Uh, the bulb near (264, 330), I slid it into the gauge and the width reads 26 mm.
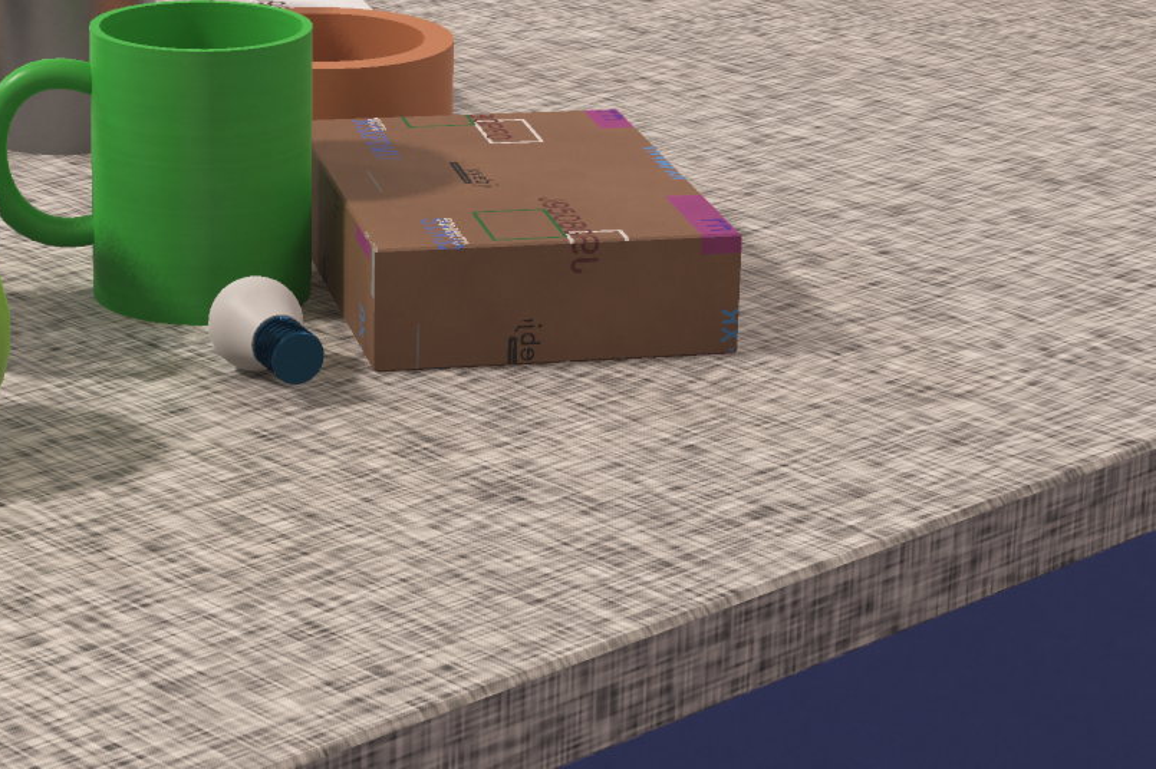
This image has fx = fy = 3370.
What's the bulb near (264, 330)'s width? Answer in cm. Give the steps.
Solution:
True size = 2.6 cm (your figure)
There's nothing to calculate: the width is 2.6 cm.
